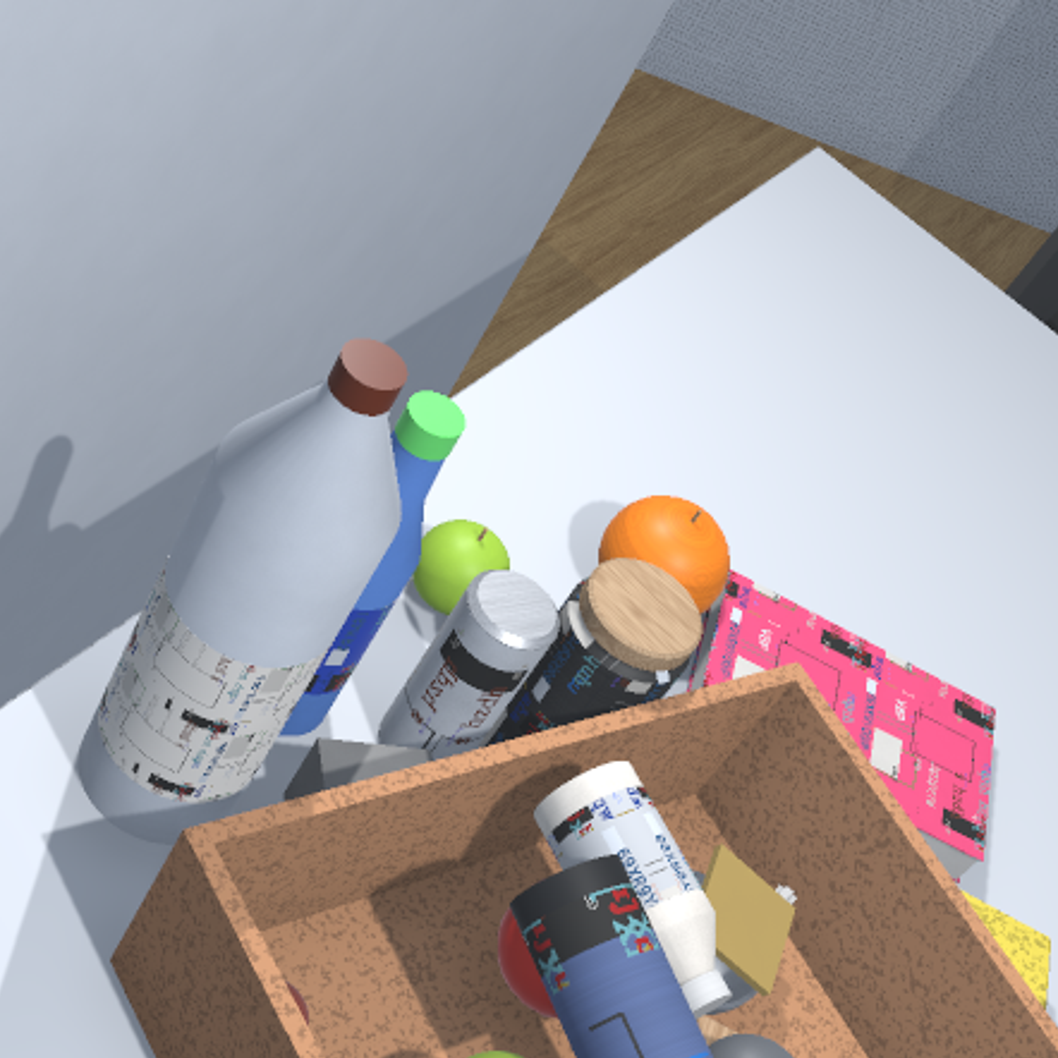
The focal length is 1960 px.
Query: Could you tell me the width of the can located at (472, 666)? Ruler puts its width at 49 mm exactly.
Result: 49 mm
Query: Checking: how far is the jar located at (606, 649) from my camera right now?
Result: ~1019 mm
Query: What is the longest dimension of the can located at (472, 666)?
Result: ~112 mm
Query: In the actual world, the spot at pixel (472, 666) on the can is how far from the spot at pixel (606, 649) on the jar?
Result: ~71 mm
